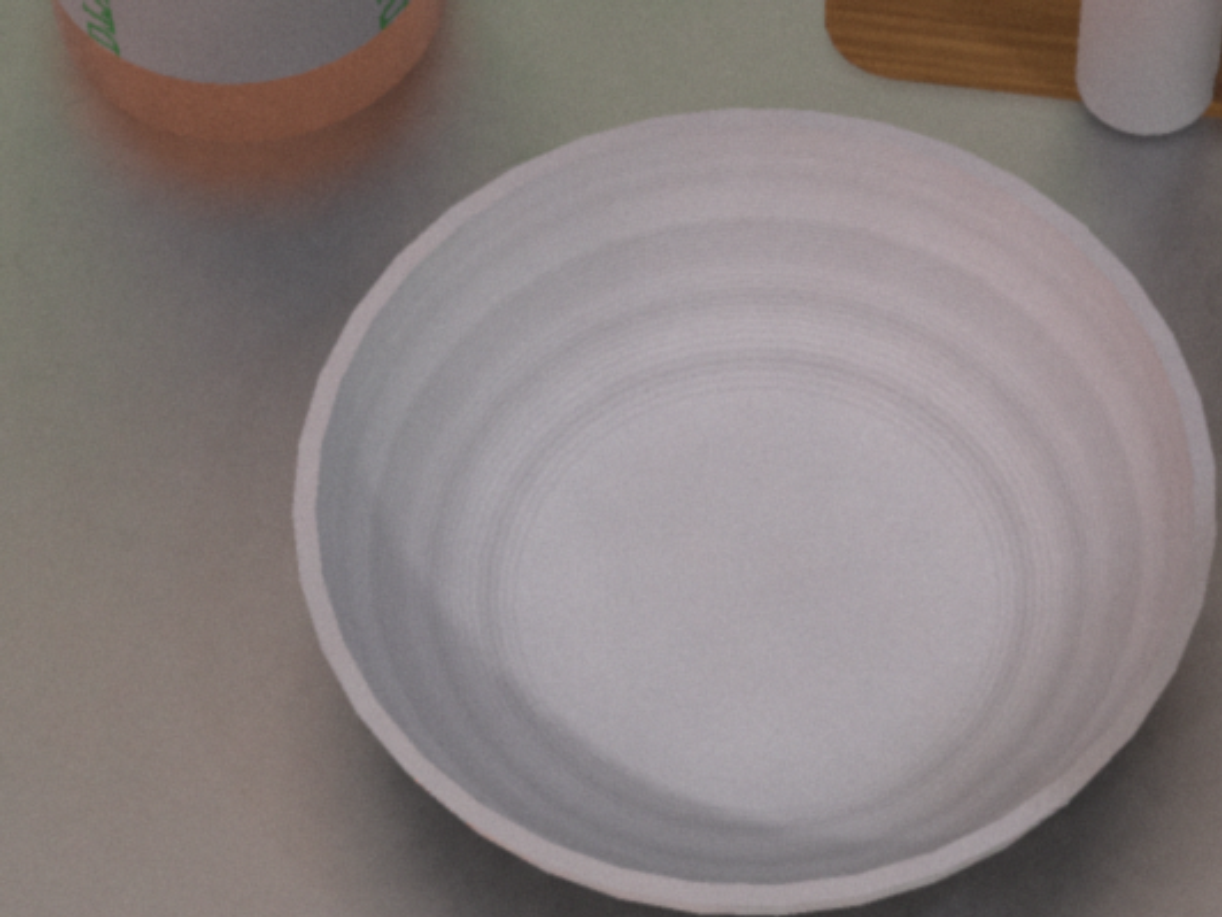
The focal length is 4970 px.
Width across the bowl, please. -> 123 mm
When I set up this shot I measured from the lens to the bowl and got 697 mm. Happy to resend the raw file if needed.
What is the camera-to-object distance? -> 697 mm
